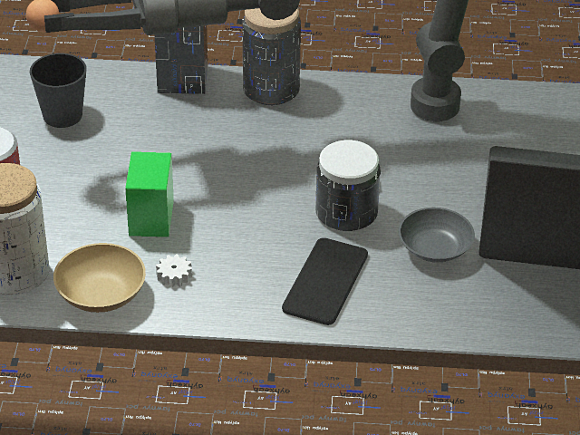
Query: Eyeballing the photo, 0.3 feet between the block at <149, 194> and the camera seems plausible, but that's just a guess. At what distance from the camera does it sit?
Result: about 7 feet
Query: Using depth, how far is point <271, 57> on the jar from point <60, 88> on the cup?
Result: about 1 foot
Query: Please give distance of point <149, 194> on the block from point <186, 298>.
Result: about 0.5 feet
